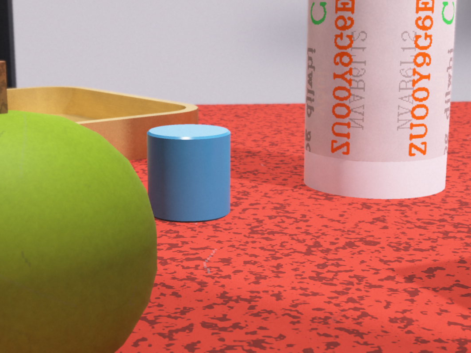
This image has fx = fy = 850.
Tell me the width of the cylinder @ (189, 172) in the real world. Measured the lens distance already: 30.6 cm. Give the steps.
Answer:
Depth = 30.6 cm (given)
Edge pixels: (147, 173), (230, 173)
Size in the image = 230 - 147 = 83 px
Real size = depth * size in the image / focal length = 30.6 * 83 / 850 = 3.0 cm
